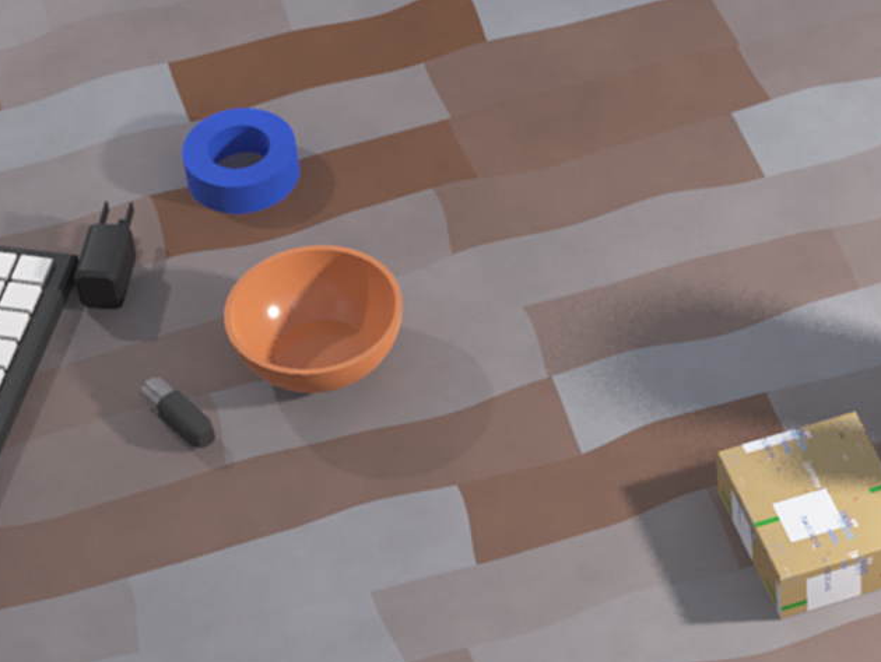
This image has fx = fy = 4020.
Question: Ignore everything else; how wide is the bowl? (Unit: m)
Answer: Roughly 0.08 meters.

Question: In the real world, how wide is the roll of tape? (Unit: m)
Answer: Roughly 0.06 meters.

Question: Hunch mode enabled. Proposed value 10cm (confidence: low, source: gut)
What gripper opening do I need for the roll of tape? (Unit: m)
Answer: Roughly 0.06 meters.

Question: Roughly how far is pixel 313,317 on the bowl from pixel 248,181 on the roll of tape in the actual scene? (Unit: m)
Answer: Roughly 0.09 meters.

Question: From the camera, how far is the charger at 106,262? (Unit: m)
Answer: Roughly 1.97 meters.

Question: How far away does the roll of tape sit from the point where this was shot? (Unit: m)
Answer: Roughly 2.01 meters.

